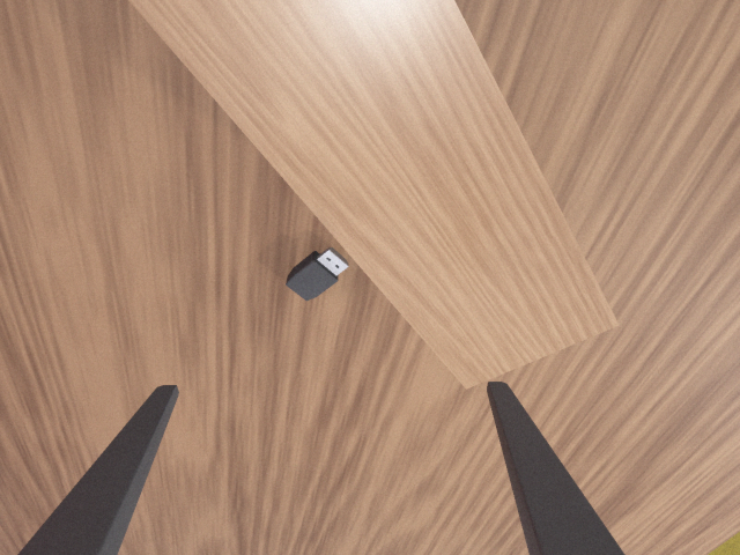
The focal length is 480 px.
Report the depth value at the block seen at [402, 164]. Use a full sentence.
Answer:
Along the camera's viewing axis, the block seen at [402, 164] is 12.6 cm out.
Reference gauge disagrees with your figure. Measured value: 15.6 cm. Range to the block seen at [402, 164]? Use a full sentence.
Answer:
The camera is separated from the block seen at [402, 164] by 15.6 cm.
